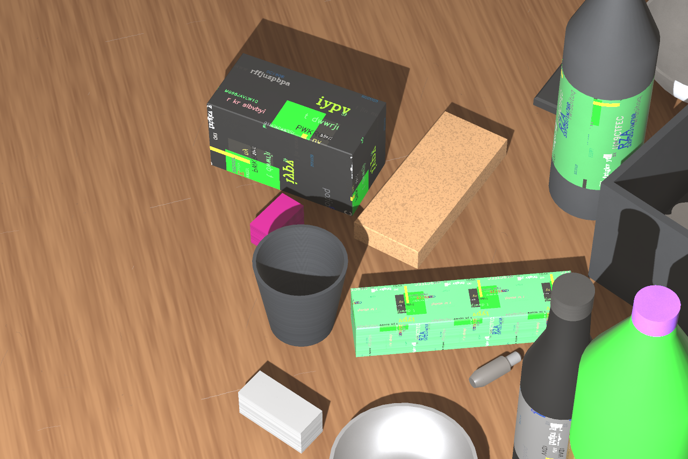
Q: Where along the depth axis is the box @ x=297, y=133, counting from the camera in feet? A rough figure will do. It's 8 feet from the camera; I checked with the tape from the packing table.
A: No need to estimate: it's 8 feet.
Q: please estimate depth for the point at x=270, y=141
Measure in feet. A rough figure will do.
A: The depth is 8 feet.
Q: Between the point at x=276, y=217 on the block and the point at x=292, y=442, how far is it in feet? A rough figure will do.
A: Straight line: 1 foot.
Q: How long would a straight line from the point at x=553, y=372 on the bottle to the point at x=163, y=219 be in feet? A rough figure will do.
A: Straight line: 2 feet.
